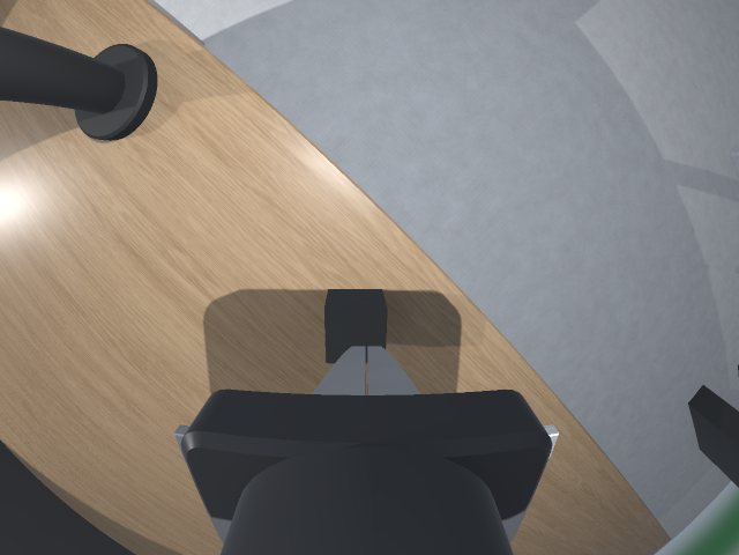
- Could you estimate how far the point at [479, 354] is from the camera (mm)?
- 319 mm.
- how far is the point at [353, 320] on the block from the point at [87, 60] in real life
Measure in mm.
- 287 mm.
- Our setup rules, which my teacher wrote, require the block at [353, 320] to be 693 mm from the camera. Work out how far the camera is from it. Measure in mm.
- 254 mm.
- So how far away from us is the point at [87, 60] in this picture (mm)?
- 162 mm.
